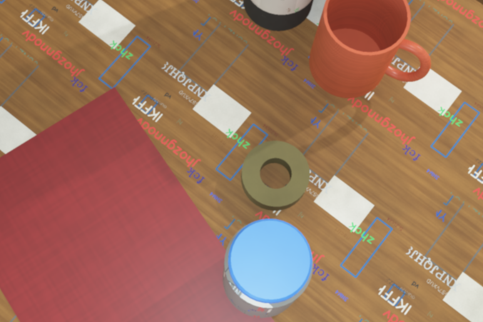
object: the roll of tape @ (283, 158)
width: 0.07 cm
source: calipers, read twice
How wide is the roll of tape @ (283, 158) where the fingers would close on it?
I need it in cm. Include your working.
0.07 cm can't be right, so I'll go by the picture.
Depth ≈ 80.5 cm
Opposite edges: (241, 175), (309, 175)
Span in the image = 309 − 241 = 68 px
Focal length ≈ 810 px
True span = depth × span in the image / focal length = 80.5 × 68 / 810 = 6.8 cm
